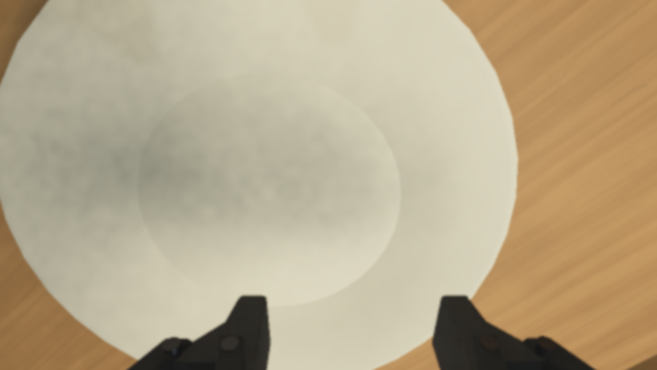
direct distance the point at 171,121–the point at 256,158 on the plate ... 36 millimetres
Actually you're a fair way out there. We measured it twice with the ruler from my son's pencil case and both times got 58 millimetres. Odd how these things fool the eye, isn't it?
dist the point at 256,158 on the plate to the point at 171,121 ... 58 millimetres
